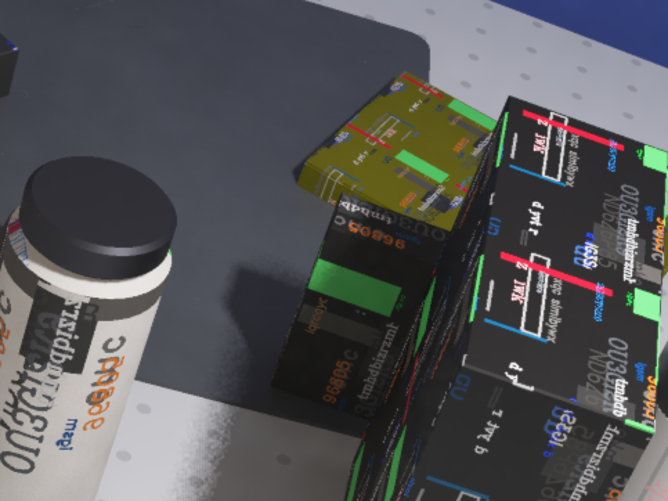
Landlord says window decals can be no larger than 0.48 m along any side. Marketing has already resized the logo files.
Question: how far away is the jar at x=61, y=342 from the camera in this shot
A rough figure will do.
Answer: ~0.76 m

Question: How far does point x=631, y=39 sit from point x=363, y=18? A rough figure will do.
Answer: ~0.27 m

